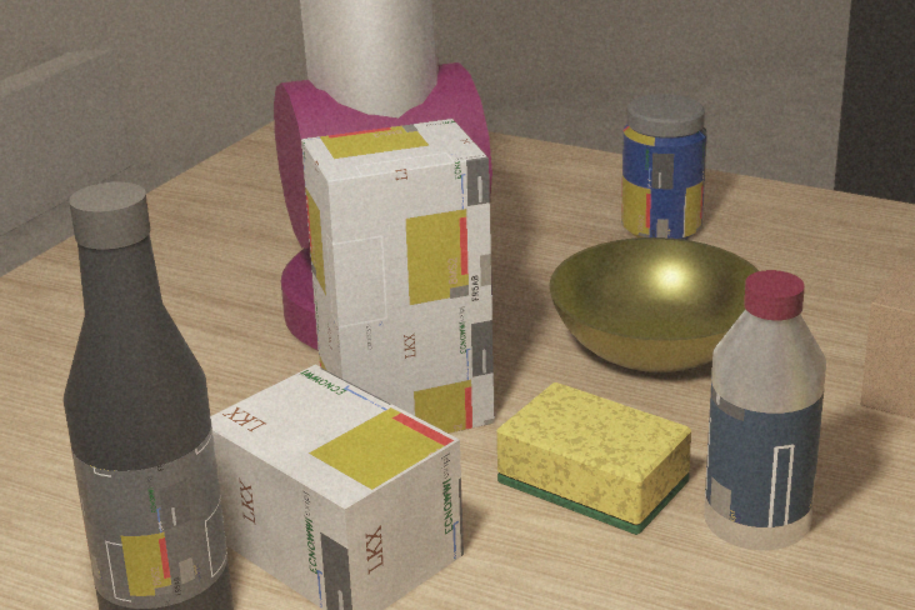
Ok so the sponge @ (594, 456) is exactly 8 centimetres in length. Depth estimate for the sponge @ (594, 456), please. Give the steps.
Physical size = 8.0 cm (your figure)
Opposite edges: (502, 426), (682, 487)
Size in the image = √((682 - 502)² + (487 - 426)²) = 190 px
Focal length ≈ 1410 px
Distance = focal length · physical size / size in the image = 1410 · 8.0 / 190 = 59.4 cm
